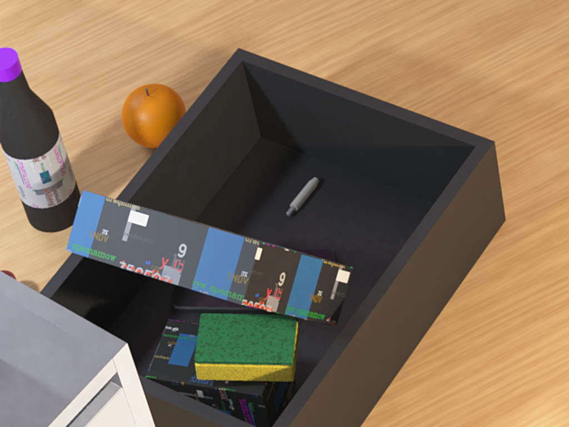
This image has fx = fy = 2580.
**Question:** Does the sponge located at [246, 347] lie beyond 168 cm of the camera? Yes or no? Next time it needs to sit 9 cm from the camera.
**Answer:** Yes.

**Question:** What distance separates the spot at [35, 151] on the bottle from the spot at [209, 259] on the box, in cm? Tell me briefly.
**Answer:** 35 cm

